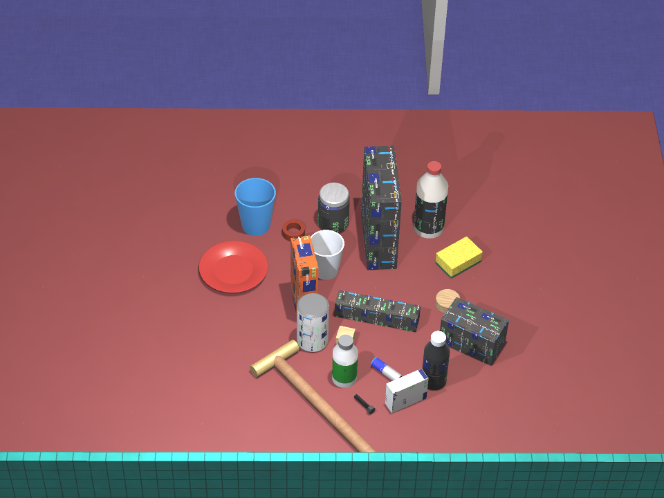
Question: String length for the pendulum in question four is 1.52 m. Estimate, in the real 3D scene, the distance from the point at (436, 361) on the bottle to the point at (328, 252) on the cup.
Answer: It's about 0.42 m.

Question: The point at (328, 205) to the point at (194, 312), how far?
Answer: I get 0.38 m.

